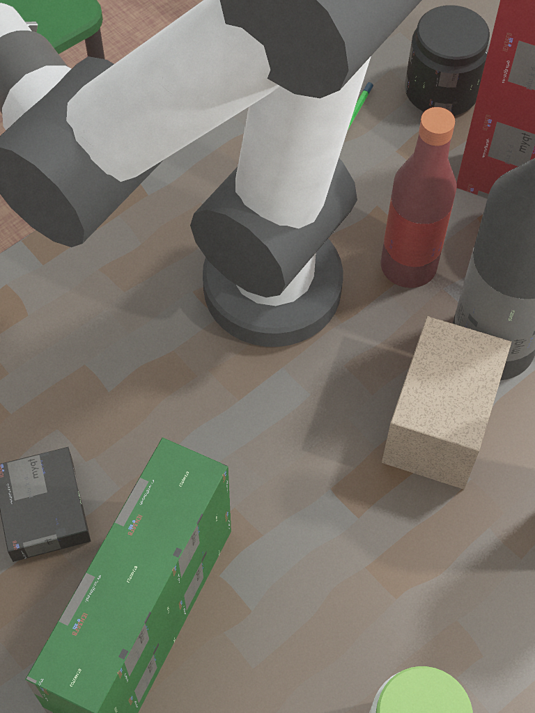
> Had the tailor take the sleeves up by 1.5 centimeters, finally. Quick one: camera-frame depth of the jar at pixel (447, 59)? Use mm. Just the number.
1293
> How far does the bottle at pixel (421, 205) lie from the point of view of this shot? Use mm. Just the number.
1140
